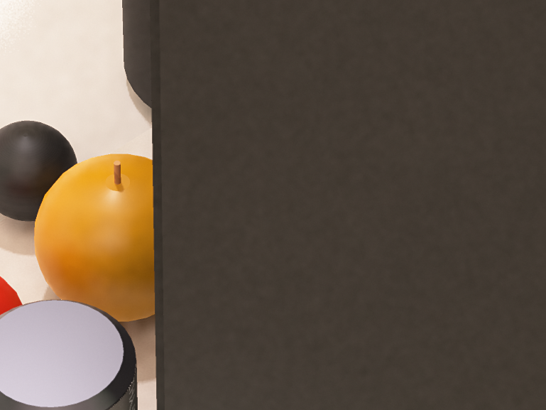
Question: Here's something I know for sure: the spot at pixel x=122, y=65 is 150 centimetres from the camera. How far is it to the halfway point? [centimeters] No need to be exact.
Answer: 75 centimetres

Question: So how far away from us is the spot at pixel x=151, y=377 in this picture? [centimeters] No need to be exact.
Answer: Approx. 134 centimetres

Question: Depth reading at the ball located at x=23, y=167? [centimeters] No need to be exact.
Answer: Approx. 138 centimetres

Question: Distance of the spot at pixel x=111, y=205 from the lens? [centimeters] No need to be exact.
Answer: Approx. 132 centimetres

